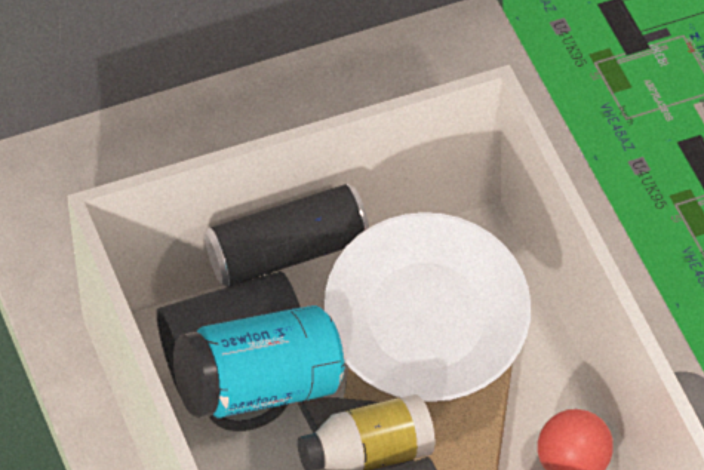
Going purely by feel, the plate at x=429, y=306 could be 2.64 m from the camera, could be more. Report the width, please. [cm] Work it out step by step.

Depth ≈ 317.0 cm
Edges: (341, 340), (521, 270)
Apparent size = sqrt((521 - 341)^2 + (340 - 270)^2) = 193 px
Focal length ≈ 3830 px
Real size = depth * apparent size / focal length = 317.0 * 193 / 3830 = 16.0 cm
